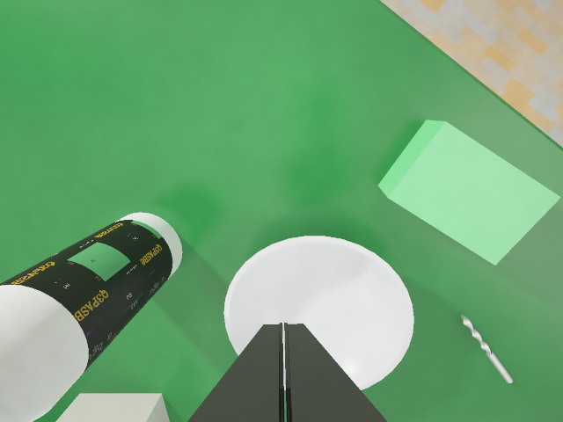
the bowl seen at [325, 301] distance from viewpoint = 207 mm
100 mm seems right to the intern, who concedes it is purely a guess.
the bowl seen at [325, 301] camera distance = 207 mm
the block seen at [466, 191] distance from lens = 153 mm
